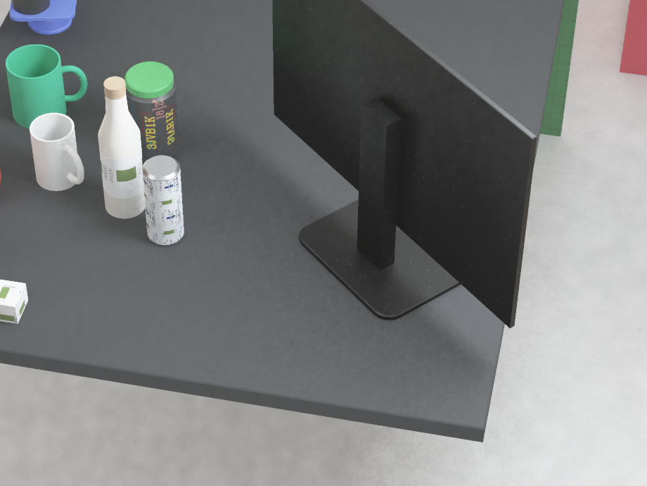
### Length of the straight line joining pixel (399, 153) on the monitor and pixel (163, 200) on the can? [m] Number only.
0.35

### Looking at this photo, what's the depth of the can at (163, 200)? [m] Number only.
2.58

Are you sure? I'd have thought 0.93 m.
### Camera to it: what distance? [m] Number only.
2.58

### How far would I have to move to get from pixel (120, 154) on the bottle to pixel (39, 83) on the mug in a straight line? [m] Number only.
0.25

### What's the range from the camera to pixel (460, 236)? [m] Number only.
2.42

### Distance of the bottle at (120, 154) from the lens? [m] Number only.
2.6

